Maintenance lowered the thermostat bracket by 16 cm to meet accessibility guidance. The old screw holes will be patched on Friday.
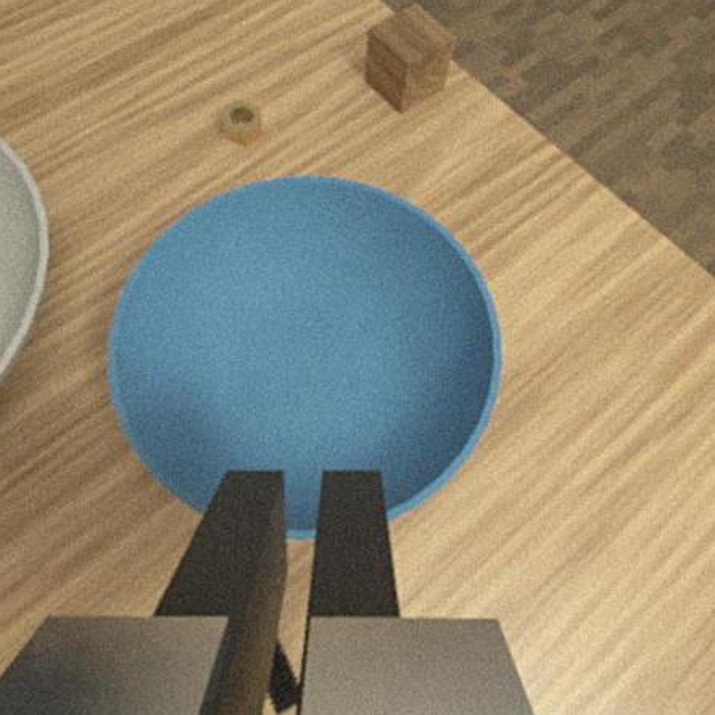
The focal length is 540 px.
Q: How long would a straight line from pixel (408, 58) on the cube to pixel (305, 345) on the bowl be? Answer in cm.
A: 15.2 cm
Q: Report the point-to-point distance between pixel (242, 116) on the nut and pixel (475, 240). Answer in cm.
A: 13.9 cm
